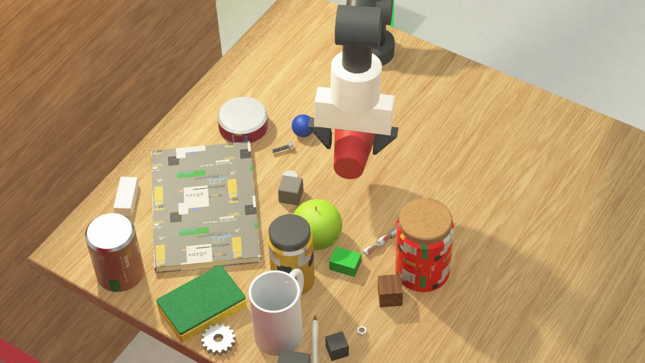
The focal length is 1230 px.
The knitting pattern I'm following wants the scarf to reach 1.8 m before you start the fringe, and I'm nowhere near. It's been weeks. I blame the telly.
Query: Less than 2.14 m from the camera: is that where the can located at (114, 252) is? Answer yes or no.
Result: Yes
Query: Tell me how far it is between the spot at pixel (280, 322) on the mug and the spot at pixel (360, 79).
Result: 0.37 m
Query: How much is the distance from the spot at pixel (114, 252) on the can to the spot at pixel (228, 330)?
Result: 0.2 m
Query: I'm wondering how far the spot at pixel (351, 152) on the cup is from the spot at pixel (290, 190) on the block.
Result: 0.13 m
